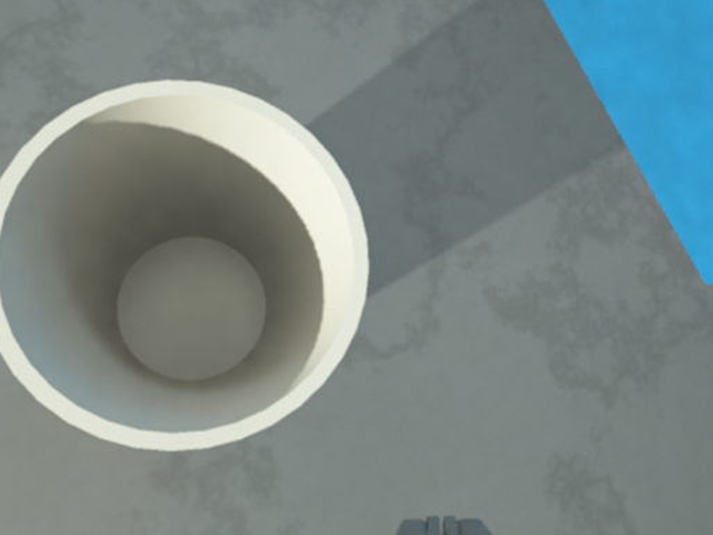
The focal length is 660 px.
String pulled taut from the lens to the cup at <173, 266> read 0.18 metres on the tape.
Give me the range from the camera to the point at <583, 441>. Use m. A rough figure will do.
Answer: 0.2
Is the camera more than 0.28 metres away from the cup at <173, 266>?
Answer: No
